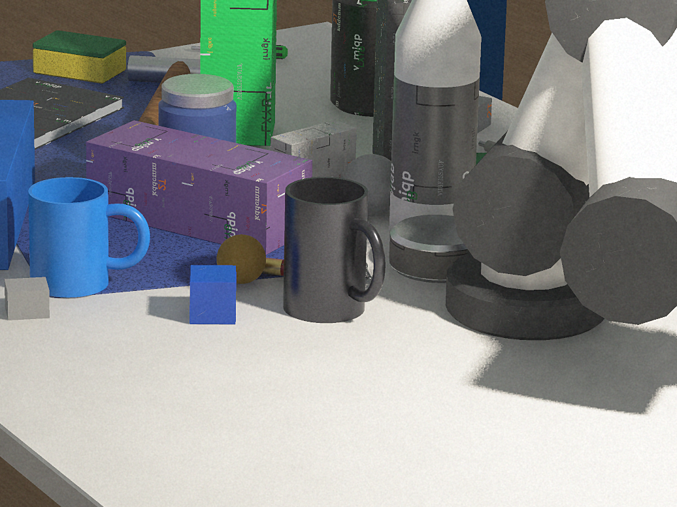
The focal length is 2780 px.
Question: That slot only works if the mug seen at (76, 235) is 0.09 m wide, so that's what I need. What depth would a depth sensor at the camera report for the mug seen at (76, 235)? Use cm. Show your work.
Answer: Actual size ≈ 10.2 cm
Opposite edges: (29, 238), (149, 236)
Apparent size = √((149 − 29)² + (238 − 236)²) = 120 px
Depth = focal length × actual size ÷ apparent size = 2780 × 10.2 ÷ 120 = 236.3 cm
